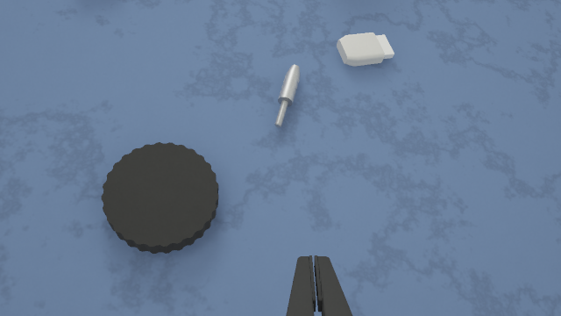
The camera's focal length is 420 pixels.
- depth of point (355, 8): 0.304 m.
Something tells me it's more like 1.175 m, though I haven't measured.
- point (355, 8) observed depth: 0.304 m.
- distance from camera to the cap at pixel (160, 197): 0.201 m.
